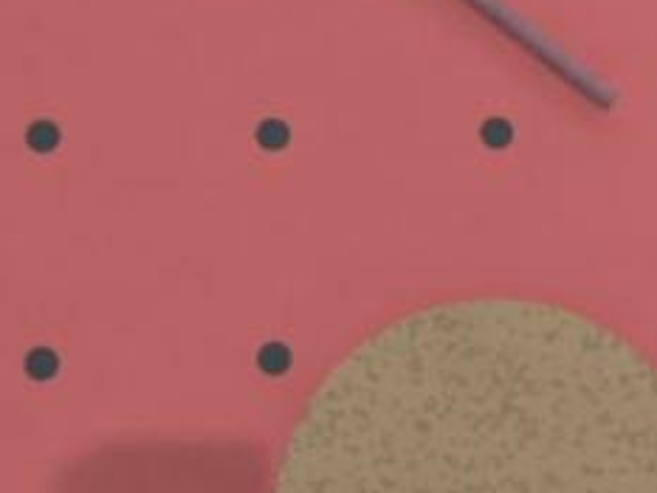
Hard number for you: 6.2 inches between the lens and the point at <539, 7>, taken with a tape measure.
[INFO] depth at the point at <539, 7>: 6.2 inches
